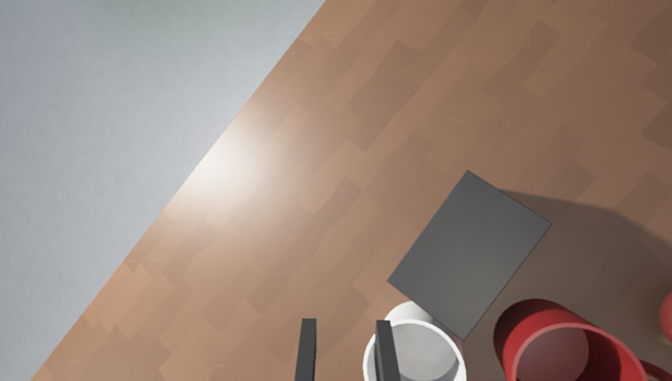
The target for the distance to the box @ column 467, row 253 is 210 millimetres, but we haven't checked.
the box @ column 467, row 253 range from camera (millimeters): 336
